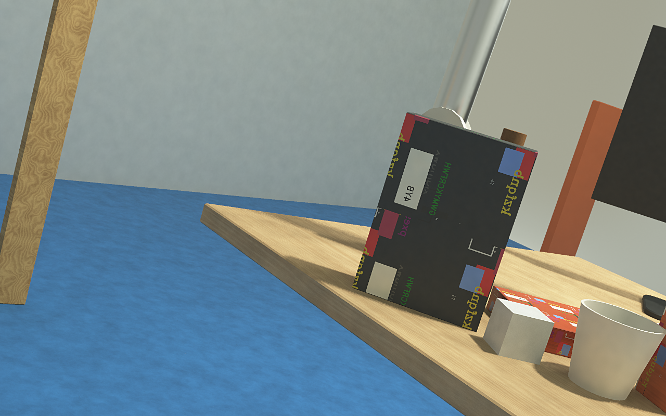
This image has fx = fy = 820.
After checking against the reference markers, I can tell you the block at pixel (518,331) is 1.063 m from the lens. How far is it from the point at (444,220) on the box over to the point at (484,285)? The vector from the point at (444,220) on the box to the point at (484,285) has a length of 0.107 m.
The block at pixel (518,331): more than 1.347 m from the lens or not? no
